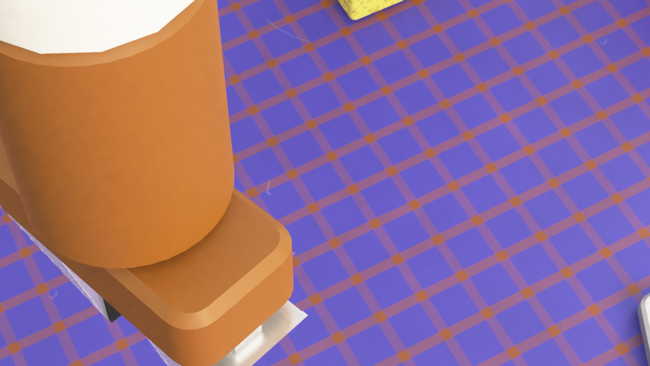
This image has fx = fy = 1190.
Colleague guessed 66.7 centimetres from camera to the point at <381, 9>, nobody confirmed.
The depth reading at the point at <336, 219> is 68.3 centimetres.
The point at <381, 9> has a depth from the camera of 76.2 centimetres.
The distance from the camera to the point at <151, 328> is 31.2 centimetres.
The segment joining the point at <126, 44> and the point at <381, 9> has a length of 52.6 centimetres.
